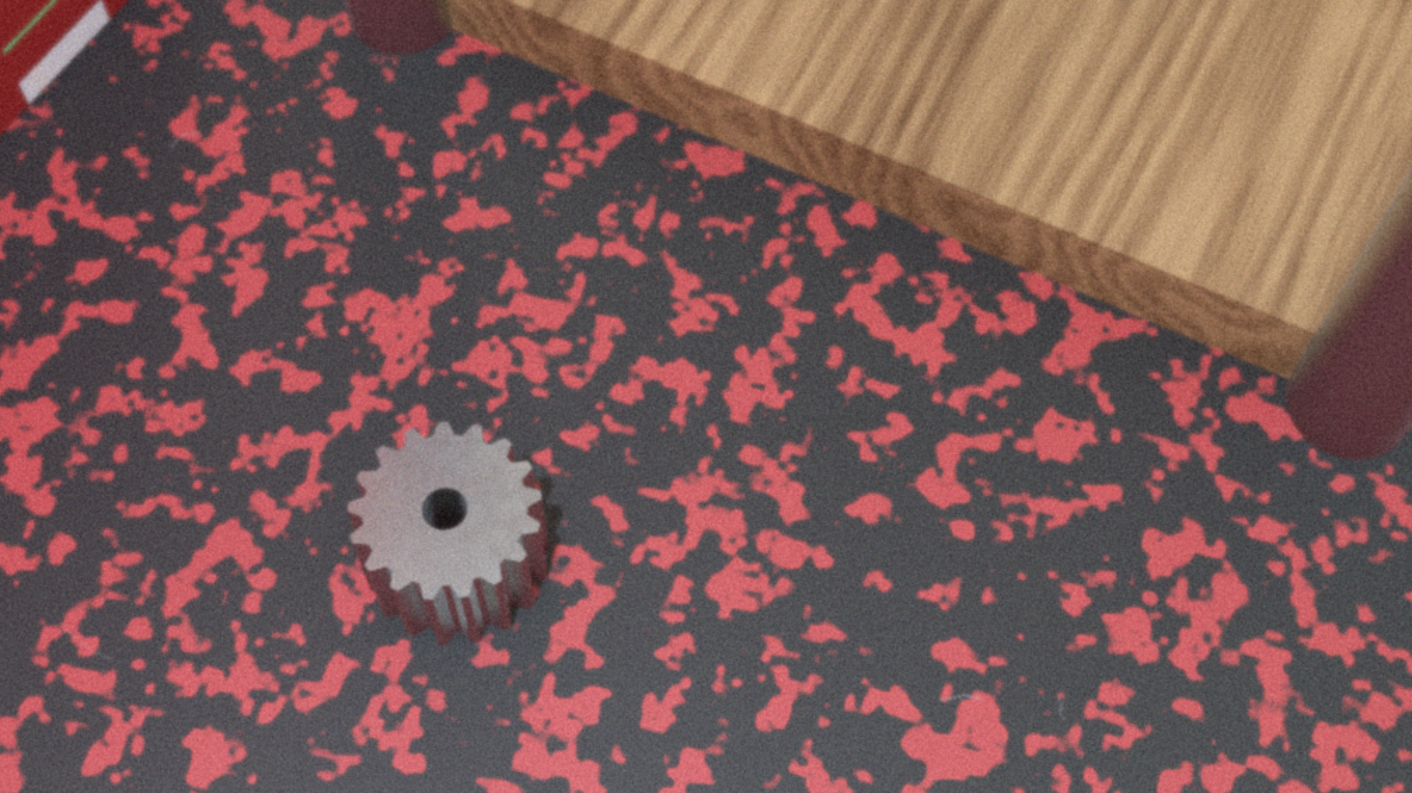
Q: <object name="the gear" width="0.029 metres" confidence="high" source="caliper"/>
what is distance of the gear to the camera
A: 0.307 metres
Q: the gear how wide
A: 0.029 metres
